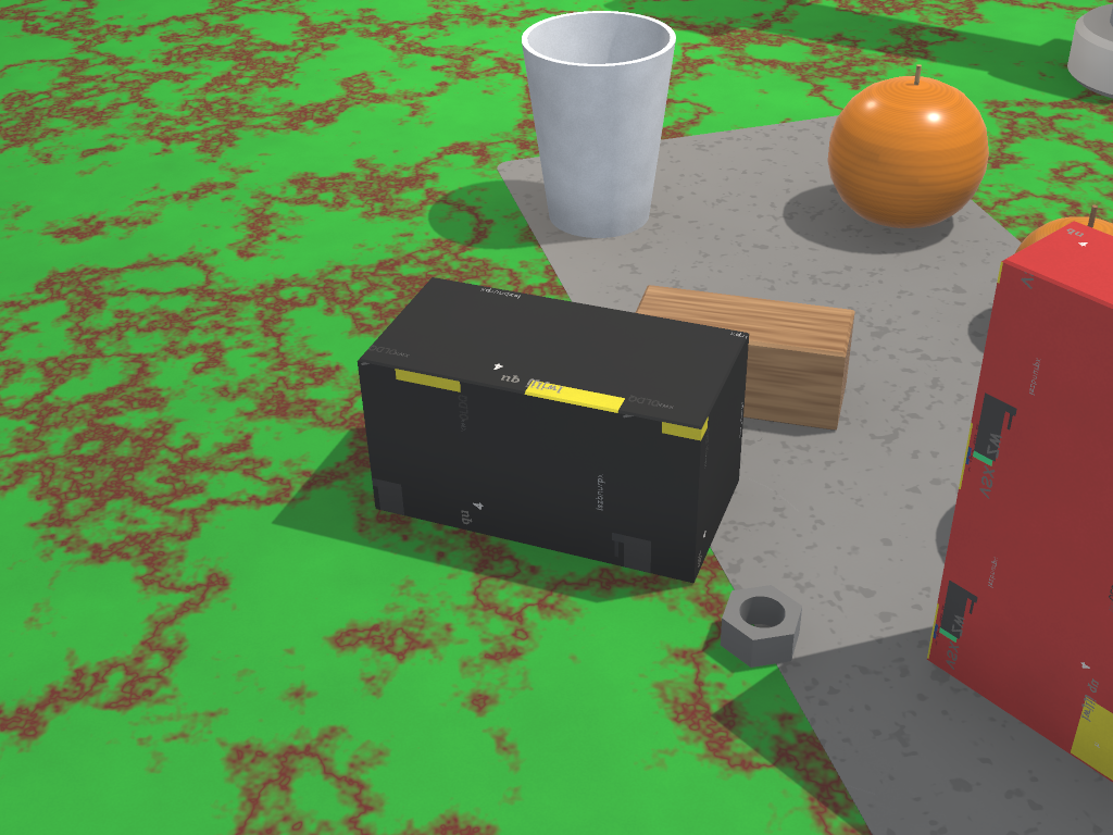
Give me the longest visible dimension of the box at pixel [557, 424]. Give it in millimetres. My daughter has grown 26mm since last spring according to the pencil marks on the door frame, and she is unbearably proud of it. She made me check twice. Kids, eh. 151
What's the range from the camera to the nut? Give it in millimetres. 482
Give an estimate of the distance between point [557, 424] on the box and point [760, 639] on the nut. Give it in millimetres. 105
